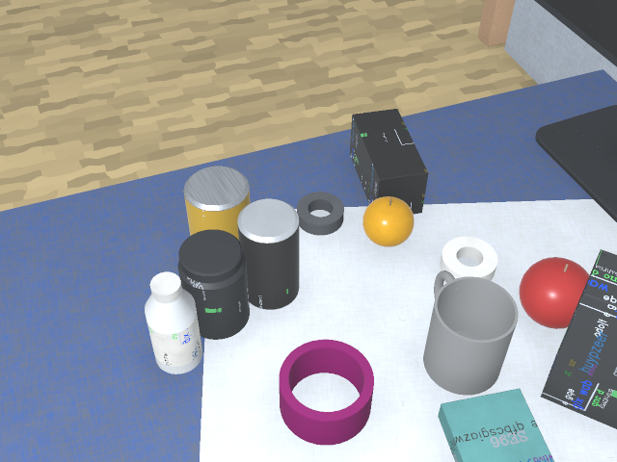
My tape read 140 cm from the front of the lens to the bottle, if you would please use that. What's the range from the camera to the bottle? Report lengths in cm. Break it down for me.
Distance = 140.0 cm (as stated)
So the depth is 140.0 cm.
